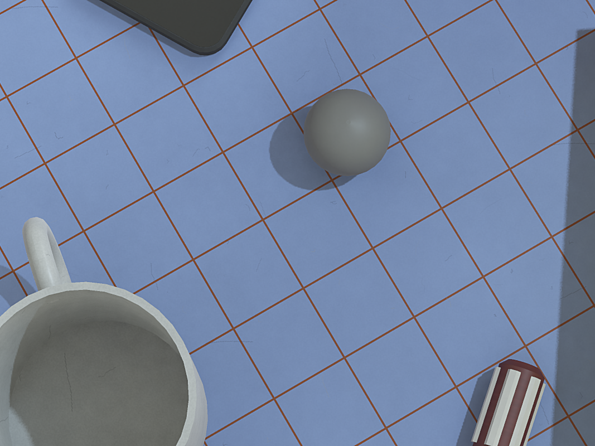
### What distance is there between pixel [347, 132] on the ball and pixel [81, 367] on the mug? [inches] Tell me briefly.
Approximately 6 inches.

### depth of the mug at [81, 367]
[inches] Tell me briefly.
That's 31.2 inches.

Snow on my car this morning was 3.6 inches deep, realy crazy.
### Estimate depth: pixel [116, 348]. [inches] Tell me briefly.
31.3 inches.

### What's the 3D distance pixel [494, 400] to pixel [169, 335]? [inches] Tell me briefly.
They're about 5.9 inches apart.

